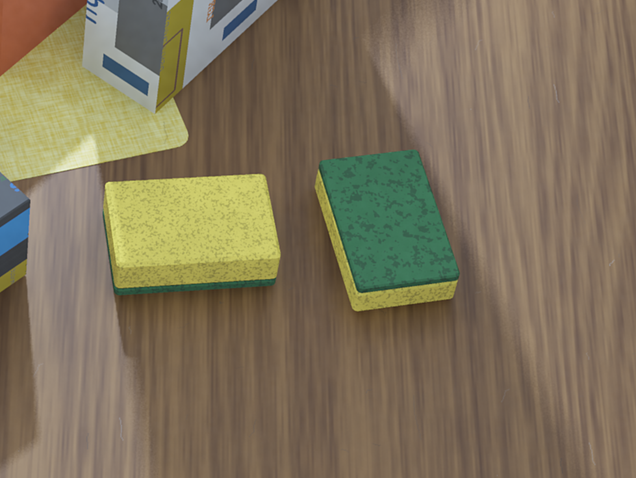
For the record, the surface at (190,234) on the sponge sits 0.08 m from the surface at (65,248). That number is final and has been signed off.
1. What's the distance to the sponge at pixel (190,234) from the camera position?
~1.5 m.
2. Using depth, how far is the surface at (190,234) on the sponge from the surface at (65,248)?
0.08 m.
